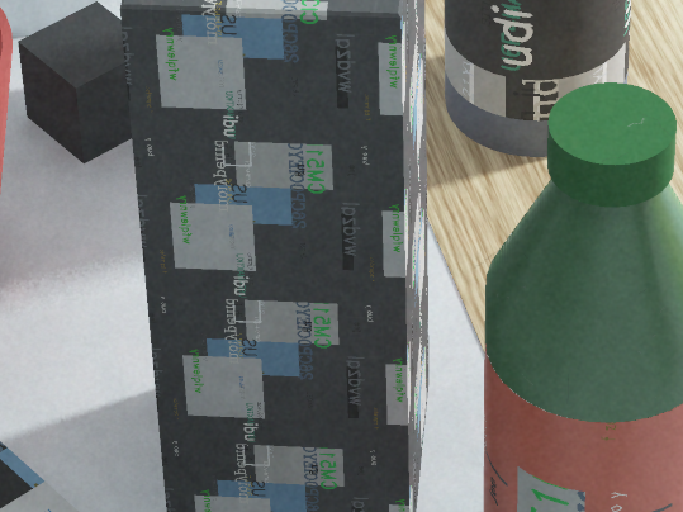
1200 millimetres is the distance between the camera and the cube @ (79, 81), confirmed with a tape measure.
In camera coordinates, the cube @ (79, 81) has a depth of 1200 millimetres.
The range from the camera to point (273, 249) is 970 millimetres.
